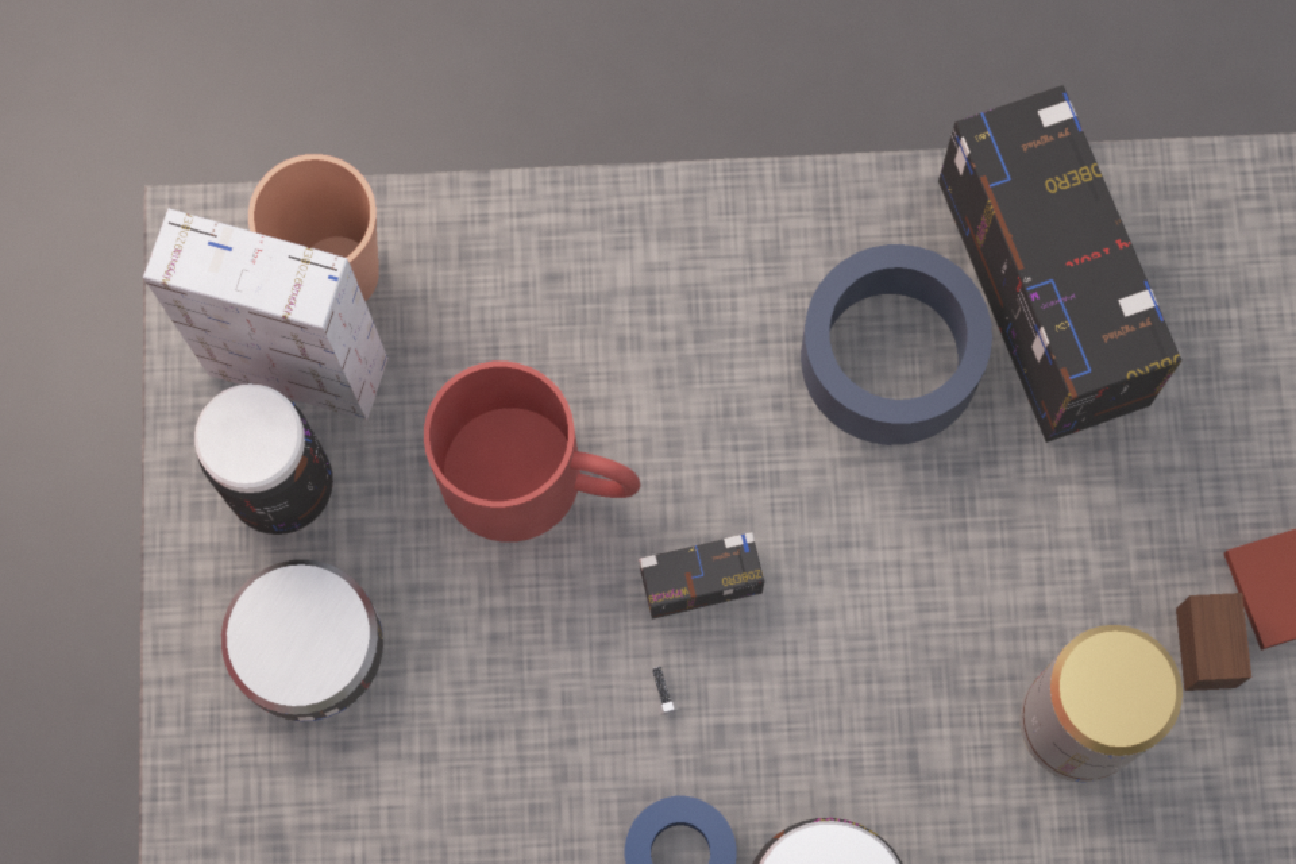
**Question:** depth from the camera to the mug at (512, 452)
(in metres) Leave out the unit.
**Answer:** 1.38

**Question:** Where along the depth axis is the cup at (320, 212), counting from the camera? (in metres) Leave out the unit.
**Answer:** 1.39

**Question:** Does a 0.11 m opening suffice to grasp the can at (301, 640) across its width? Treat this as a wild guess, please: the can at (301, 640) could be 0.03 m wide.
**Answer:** yes

